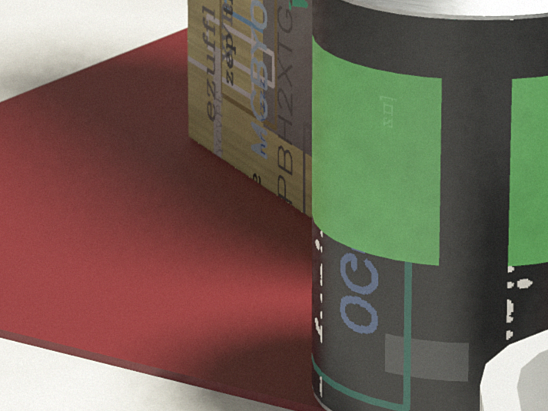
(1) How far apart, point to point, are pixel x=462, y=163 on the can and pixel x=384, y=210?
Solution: 2.2 cm
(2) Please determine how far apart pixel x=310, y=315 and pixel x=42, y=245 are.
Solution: 9 cm
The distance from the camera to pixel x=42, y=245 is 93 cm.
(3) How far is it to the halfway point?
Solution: 46.5 cm
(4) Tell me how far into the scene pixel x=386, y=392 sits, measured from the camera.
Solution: 78.4 cm
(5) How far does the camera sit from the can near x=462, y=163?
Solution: 75.9 cm
